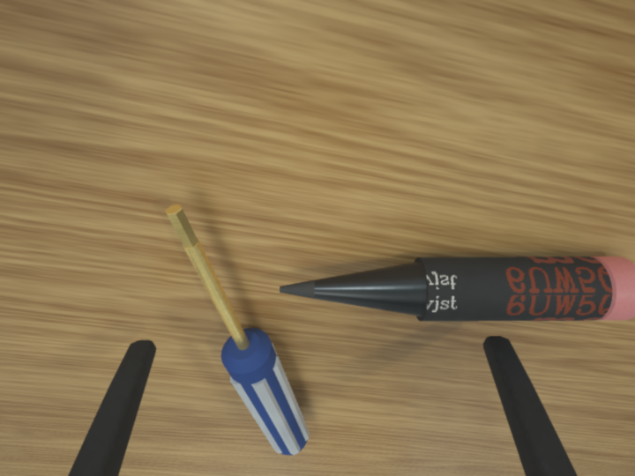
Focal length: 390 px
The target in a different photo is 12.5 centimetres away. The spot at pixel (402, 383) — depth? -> 15.4 centimetres
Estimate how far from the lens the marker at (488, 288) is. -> 9.1 centimetres
